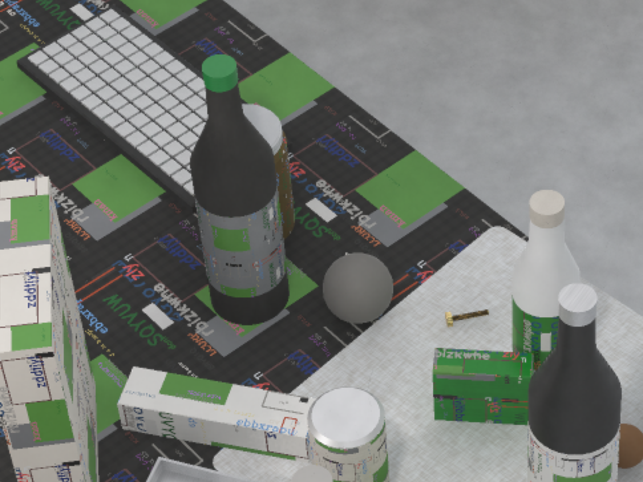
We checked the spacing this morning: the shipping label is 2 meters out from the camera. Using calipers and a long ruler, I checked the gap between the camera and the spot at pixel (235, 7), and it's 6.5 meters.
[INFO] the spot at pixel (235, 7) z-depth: 6.5 meters
